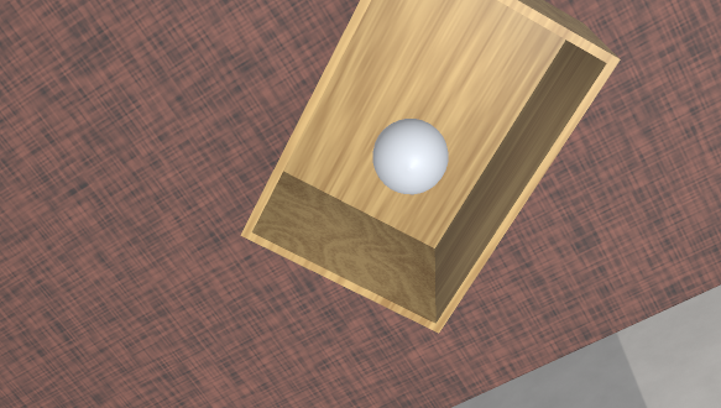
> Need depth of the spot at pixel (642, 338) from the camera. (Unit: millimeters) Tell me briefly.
Around 1005 millimetres.
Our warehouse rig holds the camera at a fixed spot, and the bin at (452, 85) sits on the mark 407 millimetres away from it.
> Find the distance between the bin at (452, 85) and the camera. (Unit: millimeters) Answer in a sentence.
It's 407 millimetres.
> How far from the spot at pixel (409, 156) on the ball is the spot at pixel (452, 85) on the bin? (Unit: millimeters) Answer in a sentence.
I get 49 millimetres.
